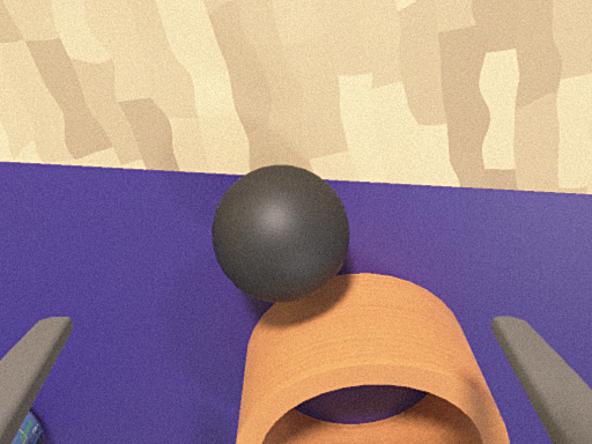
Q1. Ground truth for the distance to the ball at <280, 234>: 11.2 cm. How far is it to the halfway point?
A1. 5.6 cm

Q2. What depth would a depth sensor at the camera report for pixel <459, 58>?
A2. 12.8 cm

